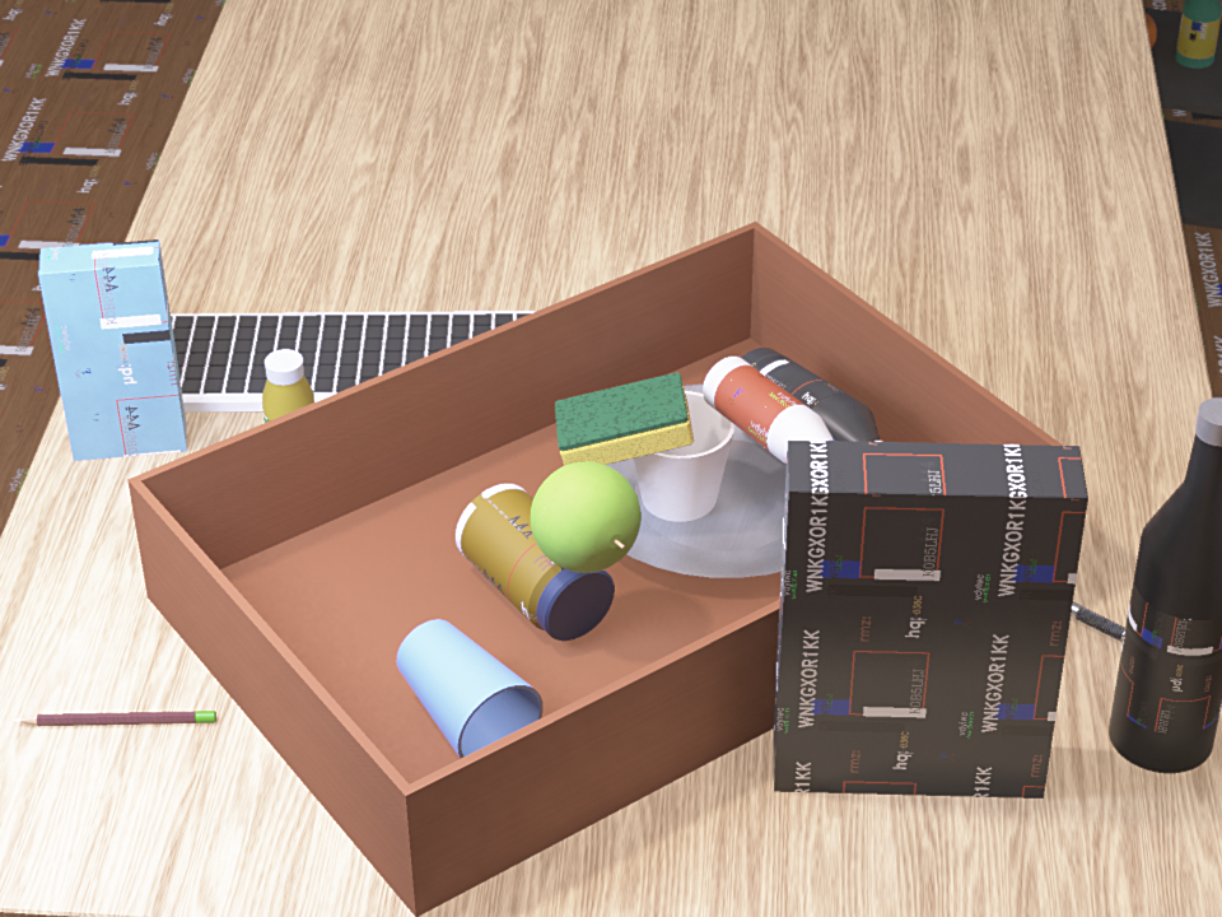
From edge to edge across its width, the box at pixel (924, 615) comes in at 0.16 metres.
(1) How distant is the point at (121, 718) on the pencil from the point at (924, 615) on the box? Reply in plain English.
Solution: I get 0.5 metres.
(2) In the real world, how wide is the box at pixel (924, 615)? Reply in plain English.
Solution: 0.16 metres
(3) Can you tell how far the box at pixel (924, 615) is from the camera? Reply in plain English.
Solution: 1.37 metres from the camera.
